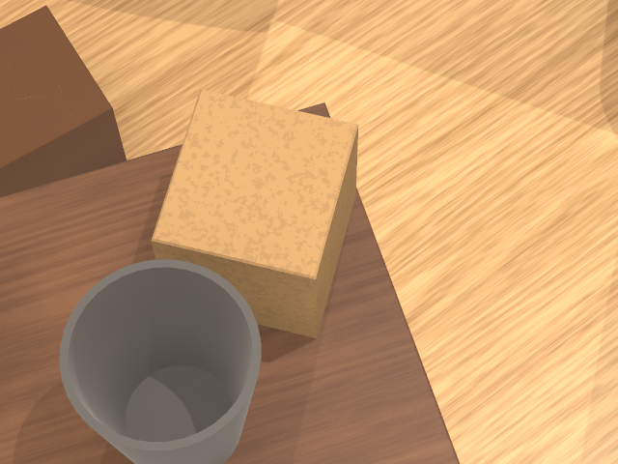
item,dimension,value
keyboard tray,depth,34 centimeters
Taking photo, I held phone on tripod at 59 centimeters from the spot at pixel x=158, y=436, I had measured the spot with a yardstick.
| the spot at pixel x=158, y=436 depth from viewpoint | 59 centimeters |
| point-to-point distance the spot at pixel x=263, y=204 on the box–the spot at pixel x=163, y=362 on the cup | 8 centimeters |
